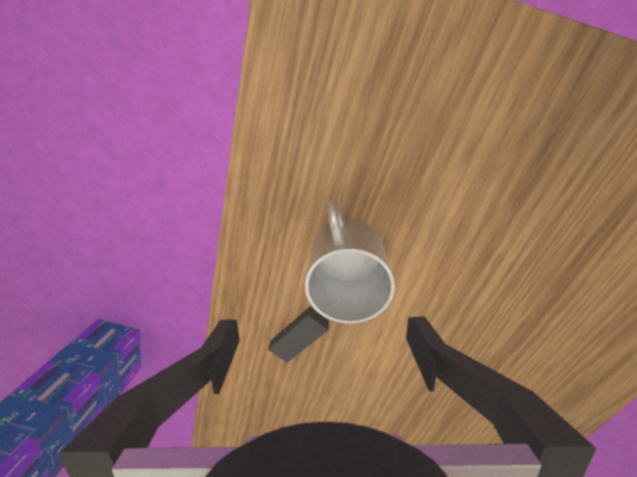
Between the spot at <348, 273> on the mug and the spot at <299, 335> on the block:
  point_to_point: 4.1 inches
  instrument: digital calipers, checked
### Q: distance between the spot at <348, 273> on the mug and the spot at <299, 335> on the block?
4.1 inches

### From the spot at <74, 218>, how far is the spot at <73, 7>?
~33 inches

